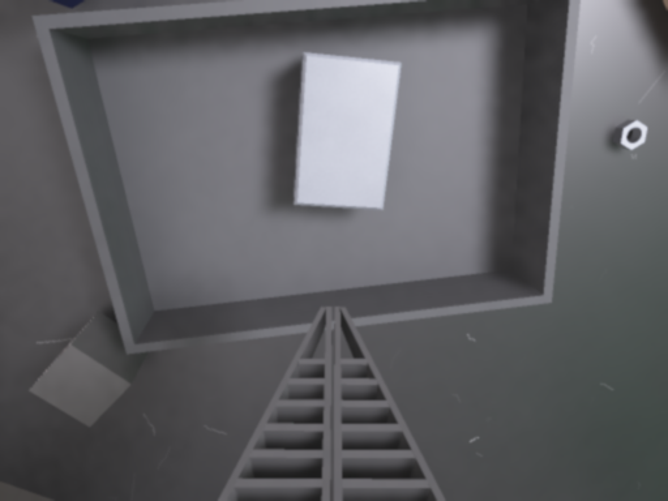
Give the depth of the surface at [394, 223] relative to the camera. about 9.5 inches
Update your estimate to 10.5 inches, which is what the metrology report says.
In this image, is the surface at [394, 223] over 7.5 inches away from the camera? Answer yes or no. yes
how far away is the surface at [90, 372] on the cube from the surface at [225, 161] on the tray about 5.3 inches
